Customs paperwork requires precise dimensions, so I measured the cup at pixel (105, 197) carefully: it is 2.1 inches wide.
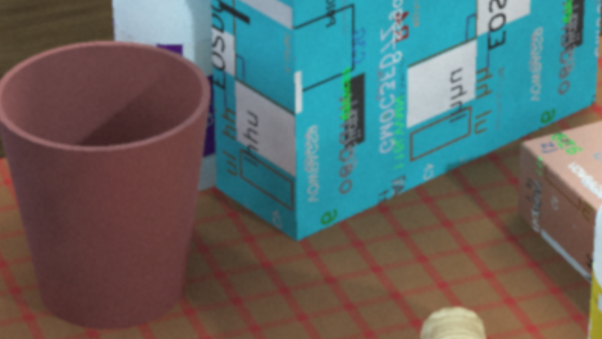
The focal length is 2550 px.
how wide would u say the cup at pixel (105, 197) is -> 2.1 inches
